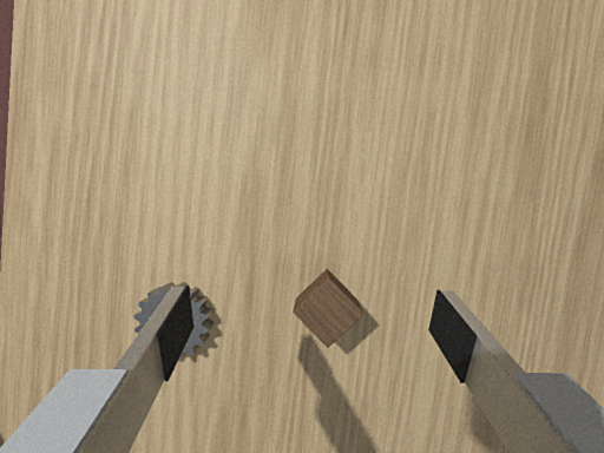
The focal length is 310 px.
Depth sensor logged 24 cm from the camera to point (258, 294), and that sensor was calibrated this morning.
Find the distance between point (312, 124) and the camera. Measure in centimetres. around 23.1 cm
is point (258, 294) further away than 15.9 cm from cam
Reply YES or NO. YES
